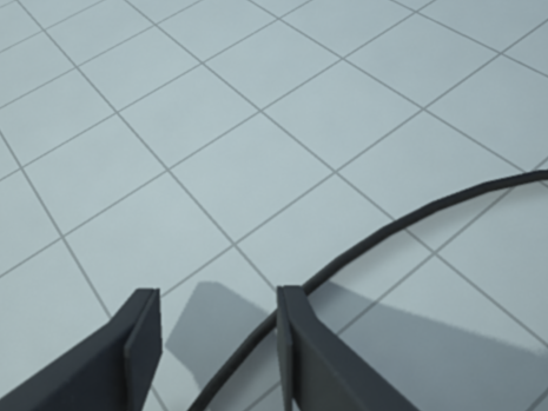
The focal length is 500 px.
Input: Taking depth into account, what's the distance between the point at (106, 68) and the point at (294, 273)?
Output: approximately 15.9 centimeters
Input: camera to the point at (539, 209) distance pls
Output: approximately 17.9 centimeters
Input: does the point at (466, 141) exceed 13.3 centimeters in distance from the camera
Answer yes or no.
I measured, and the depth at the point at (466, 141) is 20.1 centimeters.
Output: yes
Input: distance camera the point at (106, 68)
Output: approximately 26.1 centimeters
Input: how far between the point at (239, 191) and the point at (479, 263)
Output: approximately 9.1 centimeters
